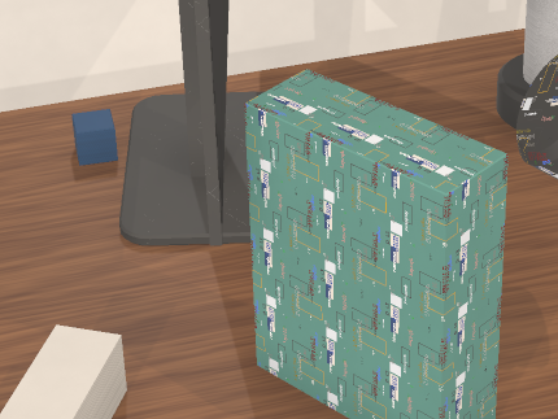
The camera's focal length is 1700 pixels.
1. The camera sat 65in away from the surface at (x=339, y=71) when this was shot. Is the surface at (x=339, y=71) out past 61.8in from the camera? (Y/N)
Y.
